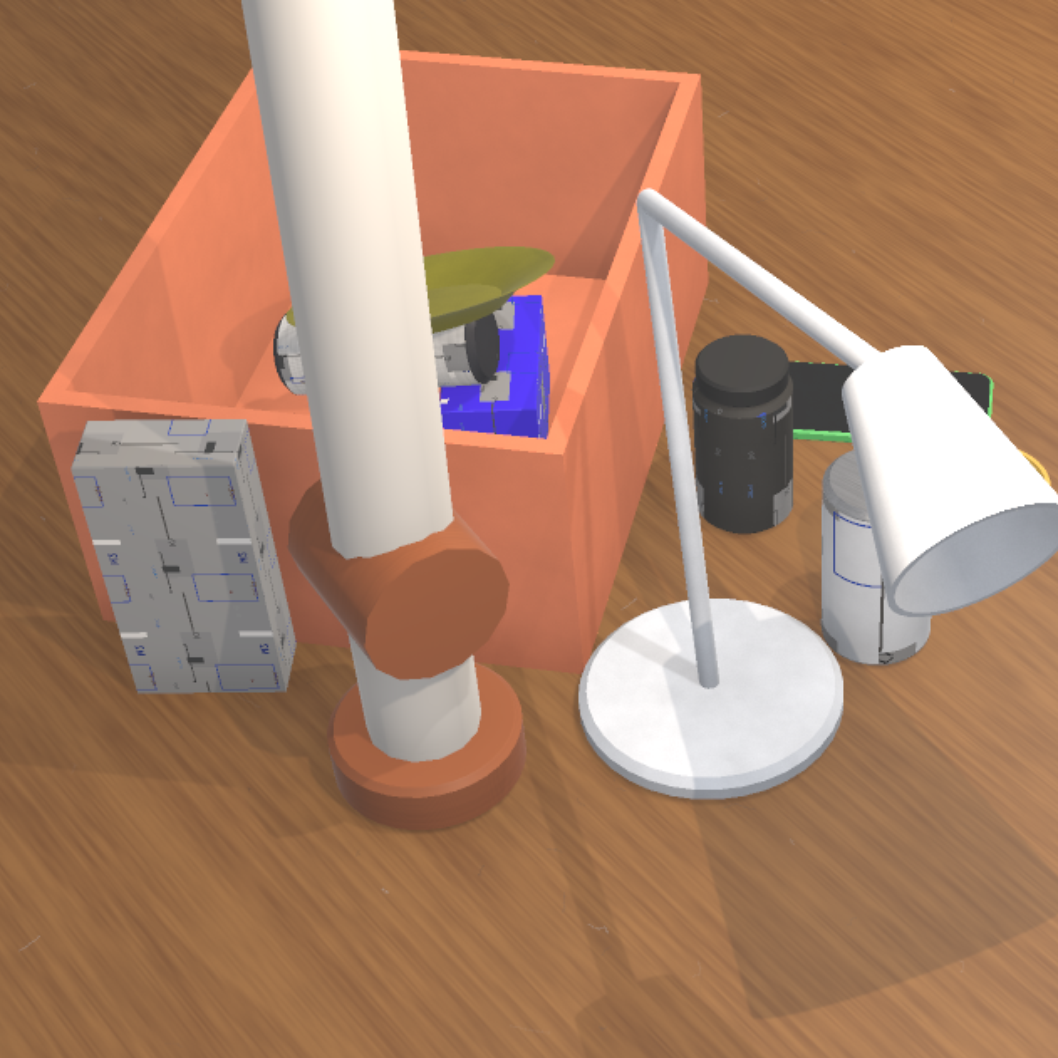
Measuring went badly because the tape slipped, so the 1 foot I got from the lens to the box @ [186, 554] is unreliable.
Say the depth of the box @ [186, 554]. approximately 4.1 feet
